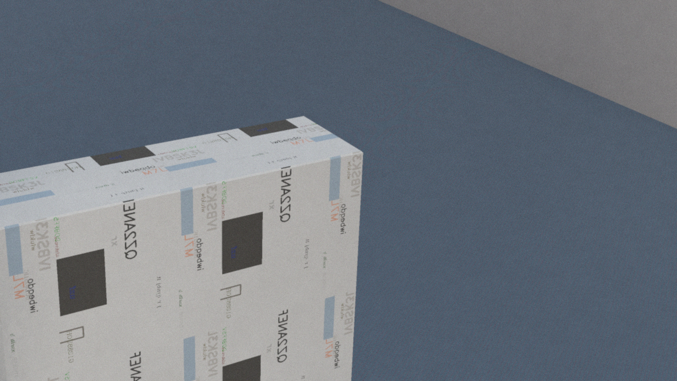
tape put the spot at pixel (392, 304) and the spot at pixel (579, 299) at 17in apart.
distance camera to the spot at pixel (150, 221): 20.6in
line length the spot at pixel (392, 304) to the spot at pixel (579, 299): 17in
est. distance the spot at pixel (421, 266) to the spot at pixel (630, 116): 52.3in
